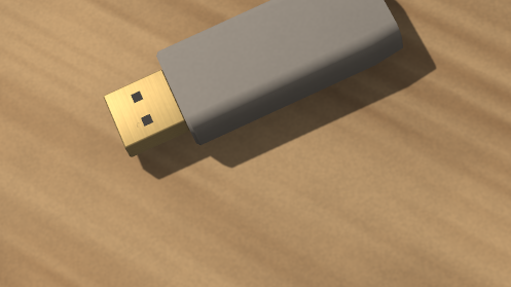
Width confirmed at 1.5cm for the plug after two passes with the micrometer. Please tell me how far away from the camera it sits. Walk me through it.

Actual span ≈ 1.5 cm (your figure)
Edge pixels: (230, 19), (272, 112)
Apparent span = √((272 − 230)² + (112 − 19)²) = 102 px
Focal length ≈ 1420 px
Distance from the camera = focal length × actual span ÷ apparent span = 1420 × 1.5 ÷ 102 = 20.9 cm
